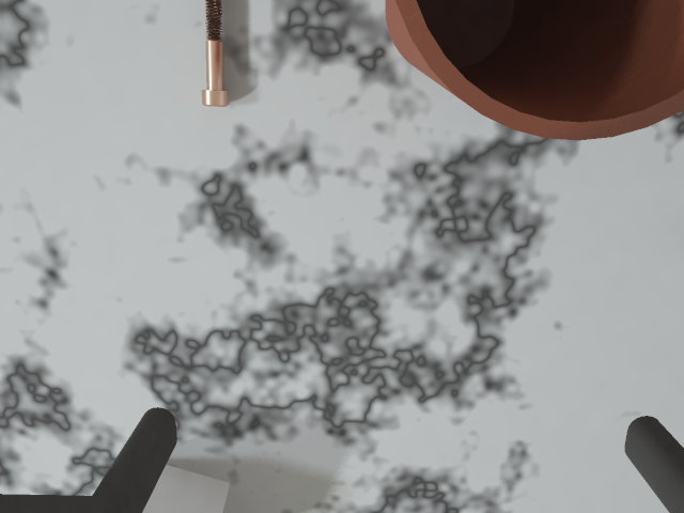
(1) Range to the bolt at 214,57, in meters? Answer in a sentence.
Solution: The range from the camera to the bolt at 214,57 is 0.192 metres.
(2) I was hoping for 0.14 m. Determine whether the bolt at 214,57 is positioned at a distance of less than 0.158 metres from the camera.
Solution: no
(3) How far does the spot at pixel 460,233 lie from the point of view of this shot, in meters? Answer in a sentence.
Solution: In camera coordinates, the spot at pixel 460,233 has a depth of 0.219 metres.
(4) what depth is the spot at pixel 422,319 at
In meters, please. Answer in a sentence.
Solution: The spot at pixel 422,319 has a depth from the camera of 0.23 metres.
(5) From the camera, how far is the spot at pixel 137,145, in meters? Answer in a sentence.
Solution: Along the camera's viewing axis, the spot at pixel 137,145 is 0.208 metres out.
